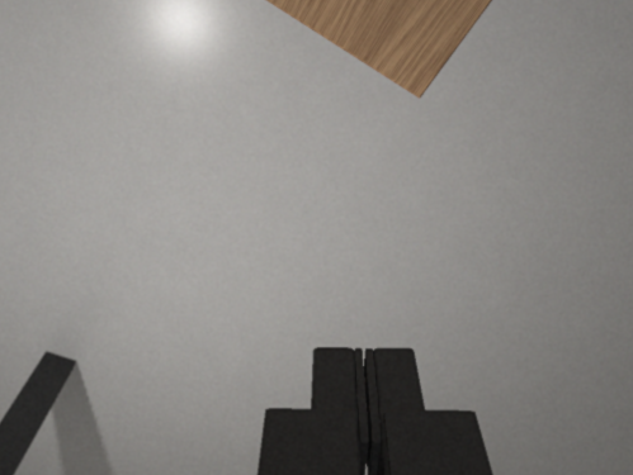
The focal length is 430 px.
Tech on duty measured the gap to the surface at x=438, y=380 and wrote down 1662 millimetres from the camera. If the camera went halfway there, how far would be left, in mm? 831 millimetres
